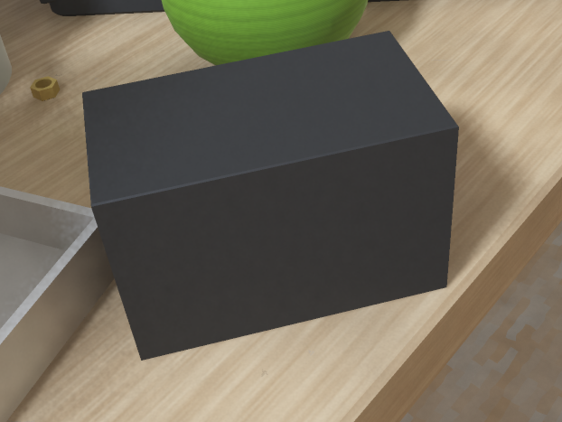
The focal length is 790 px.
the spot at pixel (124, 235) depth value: 185 millimetres
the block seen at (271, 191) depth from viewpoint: 187 millimetres
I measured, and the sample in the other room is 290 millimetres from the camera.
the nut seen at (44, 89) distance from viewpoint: 315 millimetres
